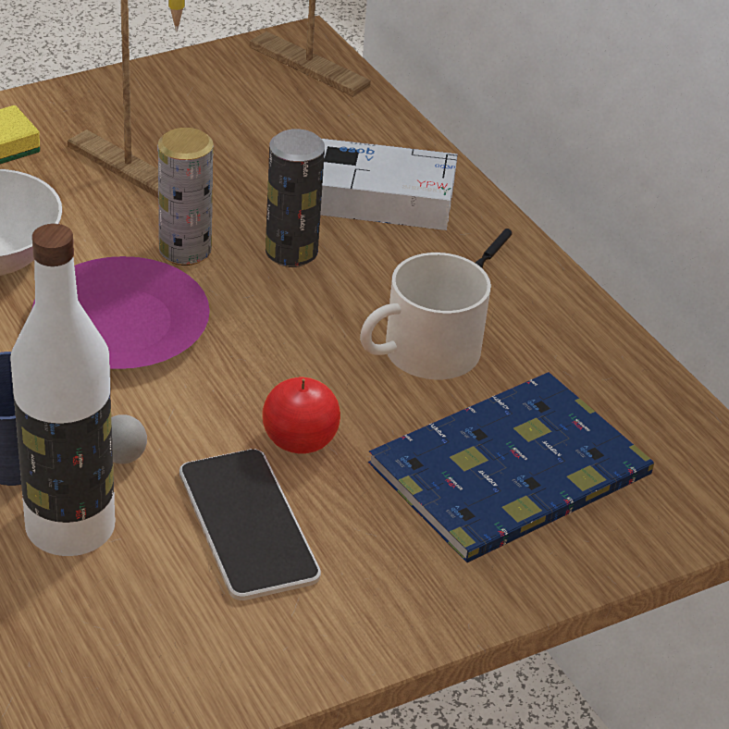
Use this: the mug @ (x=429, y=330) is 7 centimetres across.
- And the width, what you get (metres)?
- 0.07 m.
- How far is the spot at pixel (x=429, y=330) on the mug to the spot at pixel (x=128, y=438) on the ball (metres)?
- 0.21 m.
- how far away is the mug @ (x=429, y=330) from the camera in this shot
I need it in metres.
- 1.12 m.
